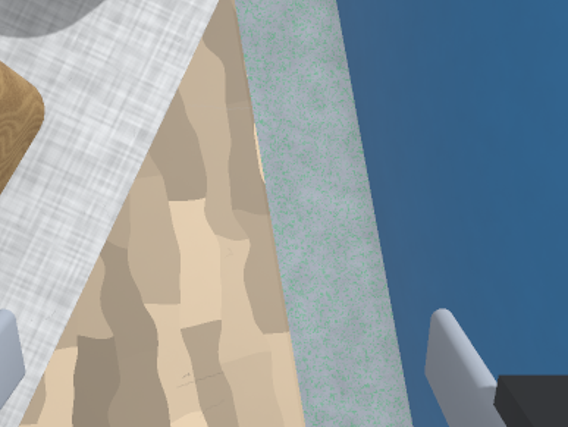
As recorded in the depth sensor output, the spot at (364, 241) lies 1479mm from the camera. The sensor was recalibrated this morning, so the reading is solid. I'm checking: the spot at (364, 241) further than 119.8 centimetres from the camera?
yes
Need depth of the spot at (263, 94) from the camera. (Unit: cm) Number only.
145.9
